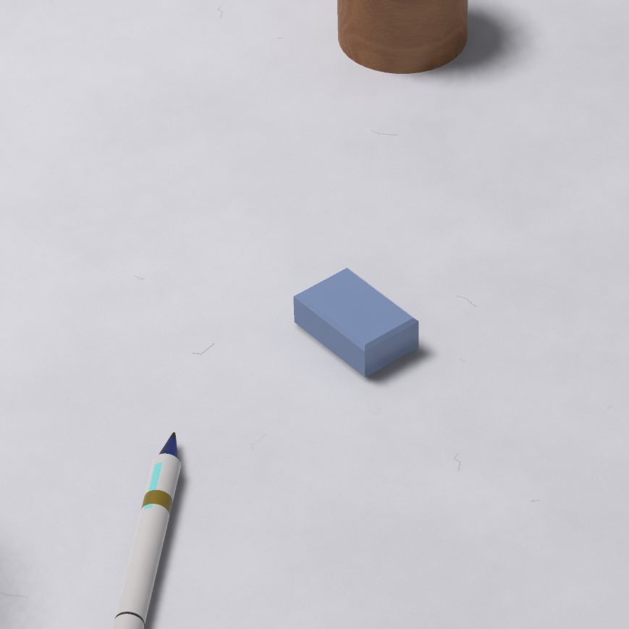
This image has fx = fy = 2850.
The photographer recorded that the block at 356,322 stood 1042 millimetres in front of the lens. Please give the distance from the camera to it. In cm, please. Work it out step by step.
Distance = 104.2 cm (from the question)
There's nothing to calculate: the depth is 104.2 cm.
